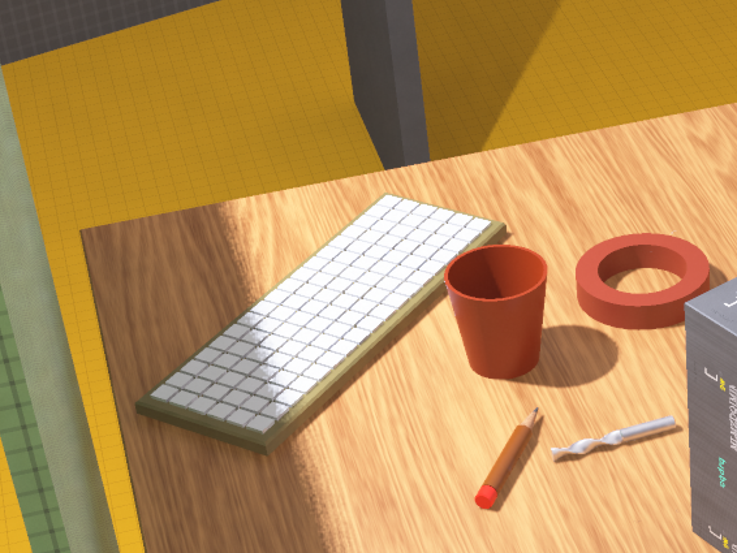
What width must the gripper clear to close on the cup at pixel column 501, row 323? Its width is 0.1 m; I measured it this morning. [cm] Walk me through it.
True span = 10.0 cm (your figure)
No estimate is needed, so the answer is 10.0 cm.
